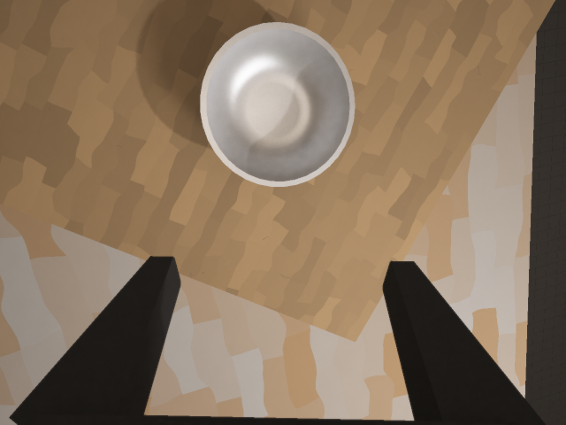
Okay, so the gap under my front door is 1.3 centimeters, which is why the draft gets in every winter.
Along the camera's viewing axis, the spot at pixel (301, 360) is 25.2 centimeters out.
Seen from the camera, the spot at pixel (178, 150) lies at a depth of 20.1 centimeters.
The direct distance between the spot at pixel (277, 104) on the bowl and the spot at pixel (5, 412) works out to 25.2 centimeters.
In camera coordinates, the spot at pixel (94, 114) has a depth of 18.8 centimeters.
